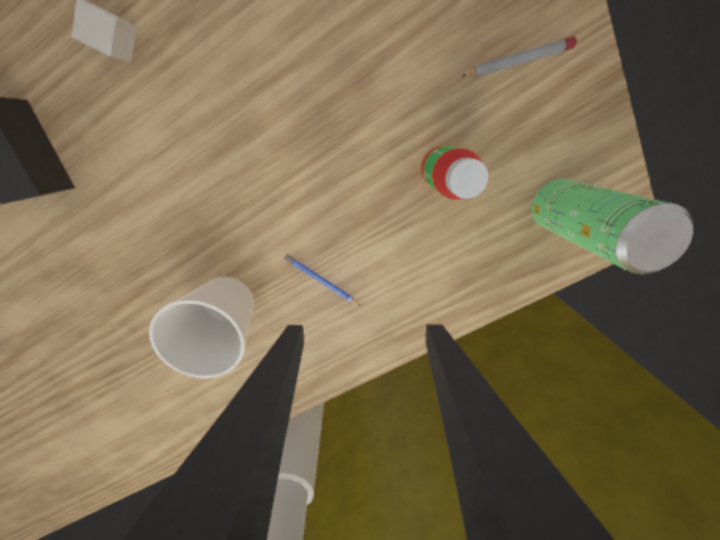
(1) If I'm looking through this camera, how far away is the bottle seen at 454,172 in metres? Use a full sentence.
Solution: The range from the camera to the bottle seen at 454,172 is 0.256 metres.
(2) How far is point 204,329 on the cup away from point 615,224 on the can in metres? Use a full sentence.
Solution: Measured point to point, point 204,329 on the cup and point 615,224 on the can are 0.407 metres apart.
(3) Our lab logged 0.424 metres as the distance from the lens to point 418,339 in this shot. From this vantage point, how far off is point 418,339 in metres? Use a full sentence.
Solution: Point 418,339 has a depth from the camera of 0.424 metres.
